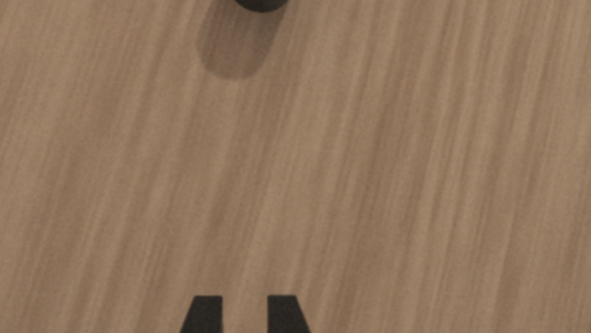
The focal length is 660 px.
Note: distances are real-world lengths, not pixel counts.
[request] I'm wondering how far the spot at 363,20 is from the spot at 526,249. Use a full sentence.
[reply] The spot at 526,249 and the spot at 363,20 are 118 mm apart.
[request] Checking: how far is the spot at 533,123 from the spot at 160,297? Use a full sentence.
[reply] Measured point to point, the spot at 533,123 and the spot at 160,297 are 172 mm apart.
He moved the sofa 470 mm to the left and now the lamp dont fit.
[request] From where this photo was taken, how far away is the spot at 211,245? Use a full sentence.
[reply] Along the camera's viewing axis, the spot at 211,245 is 254 mm out.
